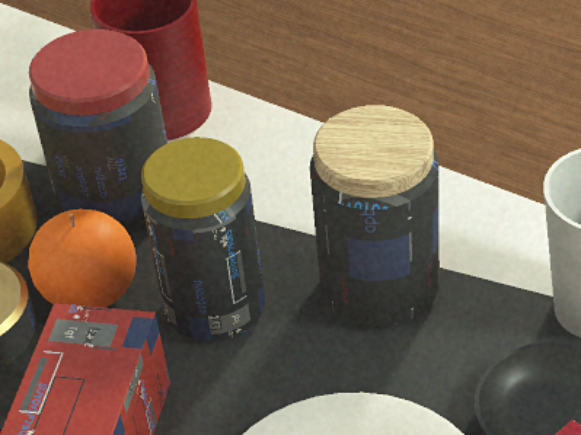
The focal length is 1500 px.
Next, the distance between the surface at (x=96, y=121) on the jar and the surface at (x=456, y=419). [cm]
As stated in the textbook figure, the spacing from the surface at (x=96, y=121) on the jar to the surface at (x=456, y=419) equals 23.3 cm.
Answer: 23.3 centimeters
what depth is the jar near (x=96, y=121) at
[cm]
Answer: 76.4 centimeters
